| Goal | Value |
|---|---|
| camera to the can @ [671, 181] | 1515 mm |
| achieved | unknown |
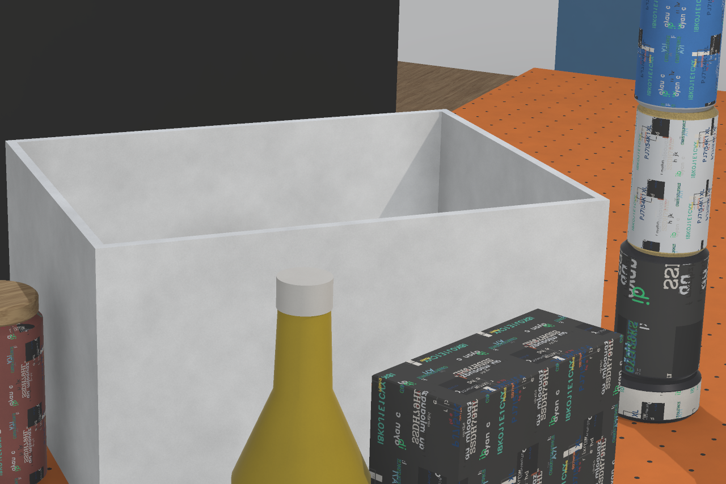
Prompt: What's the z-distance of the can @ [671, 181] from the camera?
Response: 1489 mm.

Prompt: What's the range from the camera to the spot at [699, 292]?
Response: 1530 mm.

